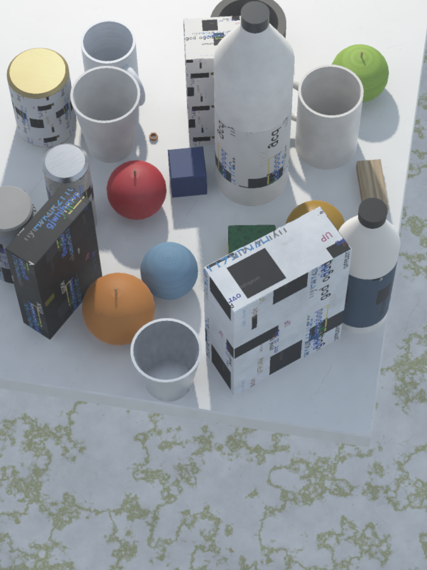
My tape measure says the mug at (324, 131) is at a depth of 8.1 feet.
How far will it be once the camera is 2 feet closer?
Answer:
That comes to 6.1 feet.
